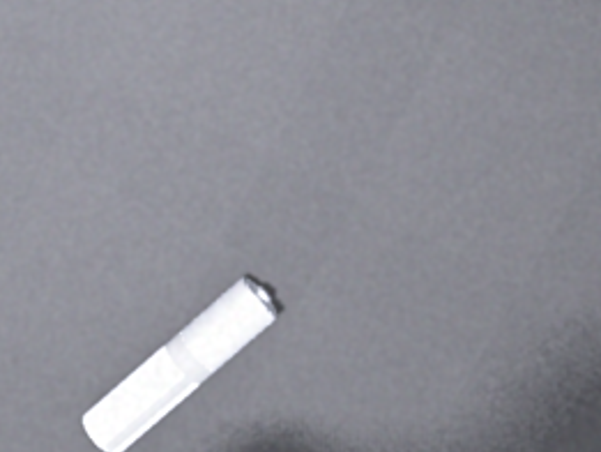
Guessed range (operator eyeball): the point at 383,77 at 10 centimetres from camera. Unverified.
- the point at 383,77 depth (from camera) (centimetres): 26
